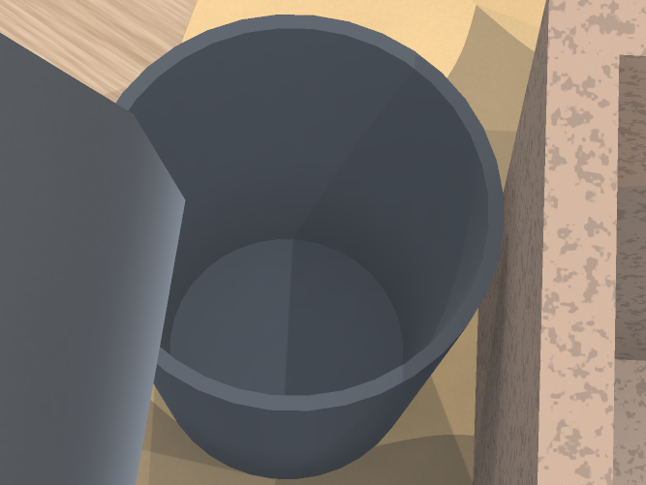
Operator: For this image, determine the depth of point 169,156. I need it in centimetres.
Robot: 63.6 centimetres.
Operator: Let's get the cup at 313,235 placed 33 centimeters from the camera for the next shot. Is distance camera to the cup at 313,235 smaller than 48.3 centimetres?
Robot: No.
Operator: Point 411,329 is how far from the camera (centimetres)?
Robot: 67.6 centimetres.
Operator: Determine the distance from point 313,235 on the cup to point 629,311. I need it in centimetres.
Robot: 7.7 centimetres.
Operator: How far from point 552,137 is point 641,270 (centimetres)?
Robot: 11.3 centimetres.
